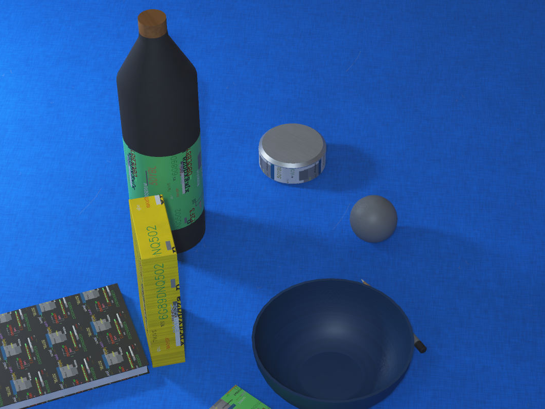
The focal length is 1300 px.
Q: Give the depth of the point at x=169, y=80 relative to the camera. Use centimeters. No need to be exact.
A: Roughly 138 cm.
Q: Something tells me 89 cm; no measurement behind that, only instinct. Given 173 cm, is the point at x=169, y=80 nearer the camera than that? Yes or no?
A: yes
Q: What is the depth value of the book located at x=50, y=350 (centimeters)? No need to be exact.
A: About 142 cm from the camera.
